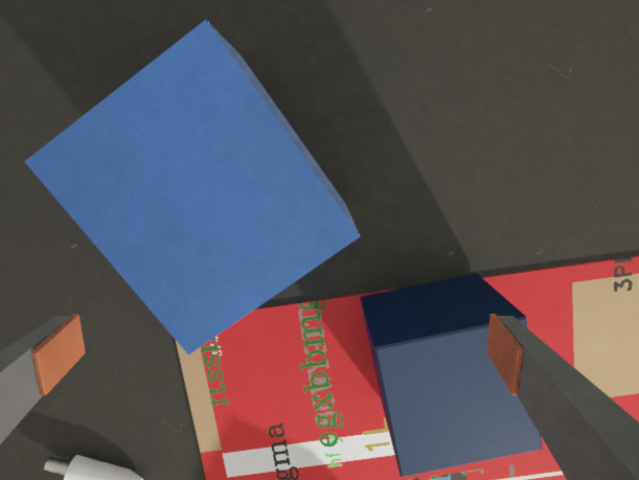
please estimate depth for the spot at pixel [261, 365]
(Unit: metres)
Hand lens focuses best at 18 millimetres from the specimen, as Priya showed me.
The depth of the spot at pixel [261, 365] is 0.211 m.
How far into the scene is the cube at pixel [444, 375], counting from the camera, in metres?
The distance from the camera to the cube at pixel [444, 375] is 0.158 m.
